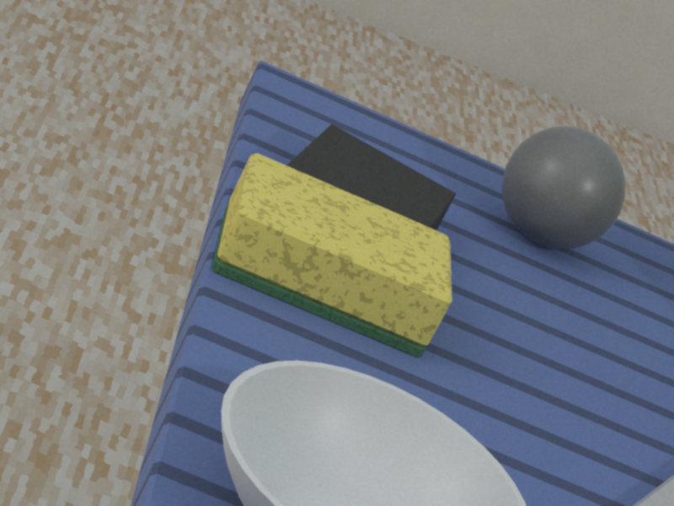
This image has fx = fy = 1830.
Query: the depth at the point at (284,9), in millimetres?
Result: 3258 millimeters
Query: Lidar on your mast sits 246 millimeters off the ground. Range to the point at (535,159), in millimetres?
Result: 968 millimeters
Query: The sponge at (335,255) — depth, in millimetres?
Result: 803 millimeters
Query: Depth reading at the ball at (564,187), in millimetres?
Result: 959 millimeters
